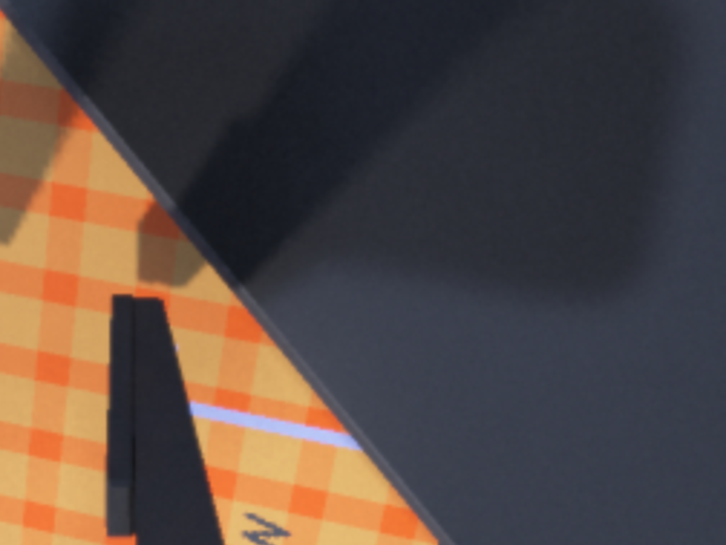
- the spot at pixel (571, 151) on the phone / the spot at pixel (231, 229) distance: 3.2 centimetres
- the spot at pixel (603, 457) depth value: 12.6 centimetres
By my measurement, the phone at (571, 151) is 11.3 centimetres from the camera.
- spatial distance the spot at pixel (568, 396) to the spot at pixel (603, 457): 0.8 centimetres
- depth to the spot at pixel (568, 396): 12.3 centimetres
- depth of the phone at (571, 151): 11.3 centimetres
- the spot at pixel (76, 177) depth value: 12.5 centimetres
